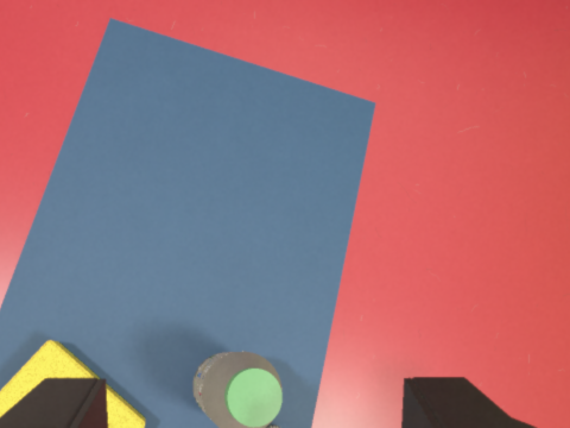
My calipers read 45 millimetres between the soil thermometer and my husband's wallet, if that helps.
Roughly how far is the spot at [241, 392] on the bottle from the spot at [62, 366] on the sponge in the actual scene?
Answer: about 147 millimetres
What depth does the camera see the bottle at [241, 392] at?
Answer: about 291 millimetres
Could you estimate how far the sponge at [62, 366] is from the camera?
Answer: about 363 millimetres
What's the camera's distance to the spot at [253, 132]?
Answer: about 477 millimetres
